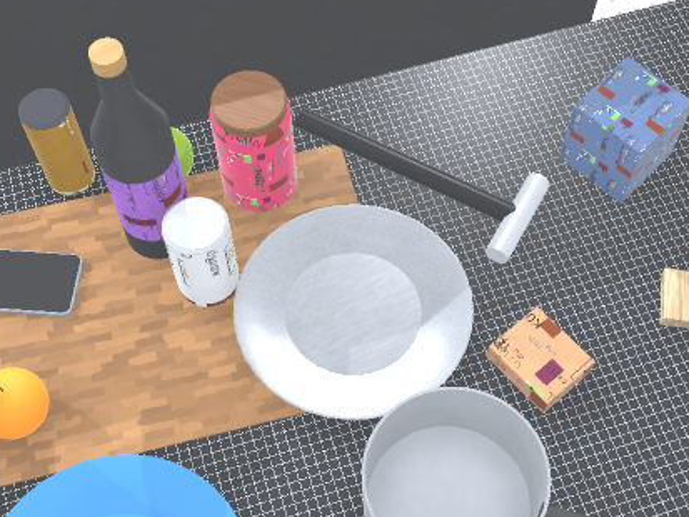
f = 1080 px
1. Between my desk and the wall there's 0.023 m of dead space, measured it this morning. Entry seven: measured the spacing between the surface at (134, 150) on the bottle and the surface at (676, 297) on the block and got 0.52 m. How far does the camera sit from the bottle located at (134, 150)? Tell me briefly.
It's 0.909 m away.
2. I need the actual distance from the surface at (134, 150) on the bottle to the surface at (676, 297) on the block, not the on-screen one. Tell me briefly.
0.52 m, going by the figure you gave.
